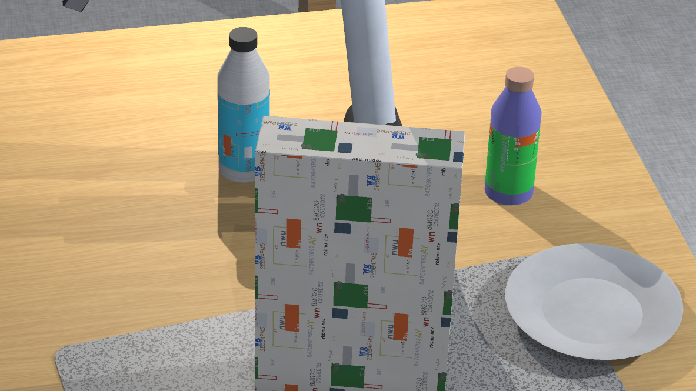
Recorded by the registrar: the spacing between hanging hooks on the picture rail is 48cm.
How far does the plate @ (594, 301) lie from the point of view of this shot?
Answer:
It's 209cm away.
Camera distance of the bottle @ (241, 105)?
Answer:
About 218cm from the camera.
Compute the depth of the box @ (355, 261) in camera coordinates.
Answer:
I'd say 185cm.
